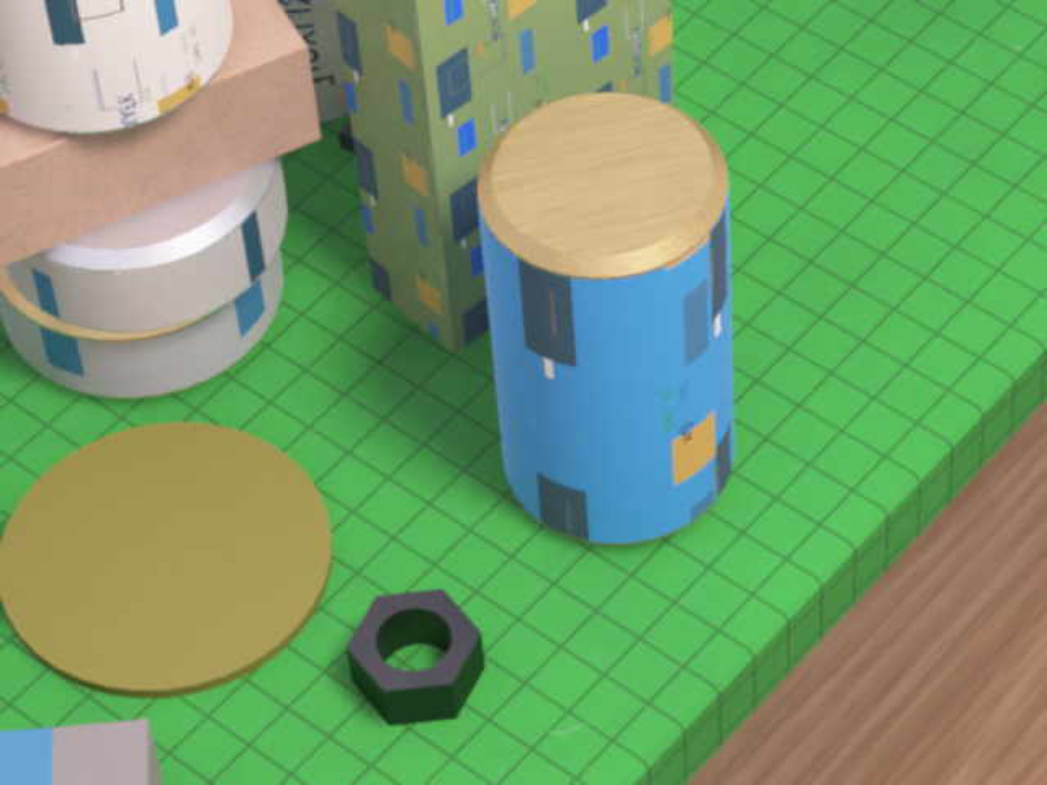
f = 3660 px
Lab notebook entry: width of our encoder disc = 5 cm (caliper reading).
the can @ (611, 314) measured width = 6 cm
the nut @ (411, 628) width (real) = 4 cm
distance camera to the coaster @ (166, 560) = 103 cm
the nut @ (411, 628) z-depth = 101 cm
